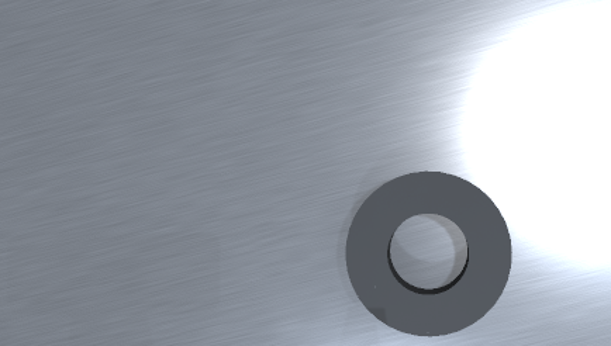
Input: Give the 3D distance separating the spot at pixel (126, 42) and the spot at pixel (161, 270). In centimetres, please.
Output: 9.8 cm
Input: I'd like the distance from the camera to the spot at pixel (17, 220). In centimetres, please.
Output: 36.5 cm
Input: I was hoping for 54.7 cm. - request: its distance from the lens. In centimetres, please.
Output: 36.5 cm
